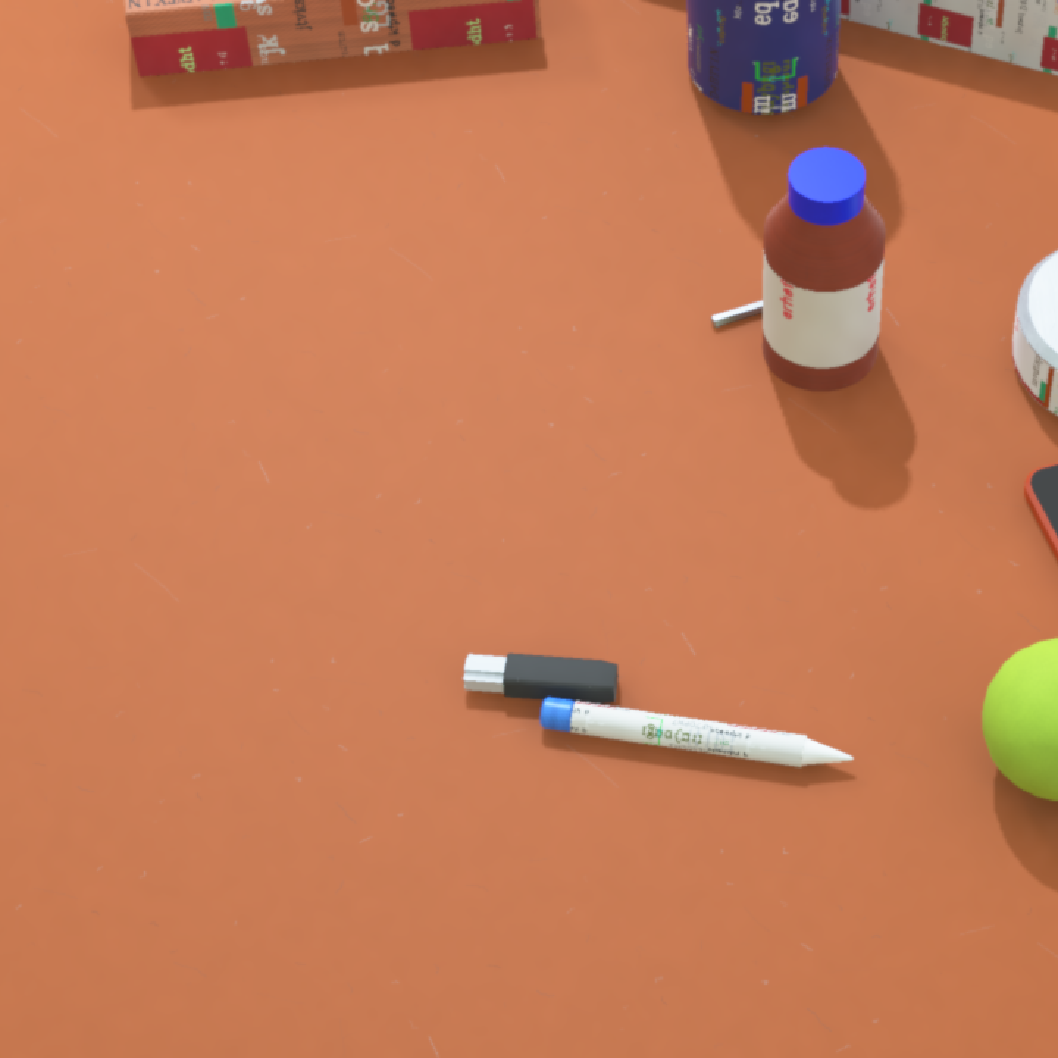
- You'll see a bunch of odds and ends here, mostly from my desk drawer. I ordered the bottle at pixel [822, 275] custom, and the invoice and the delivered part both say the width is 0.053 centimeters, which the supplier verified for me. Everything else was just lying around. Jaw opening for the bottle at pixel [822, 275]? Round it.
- That 0.053 centimeters doesn't fit this picture. I'd estimate 5 centimeters.
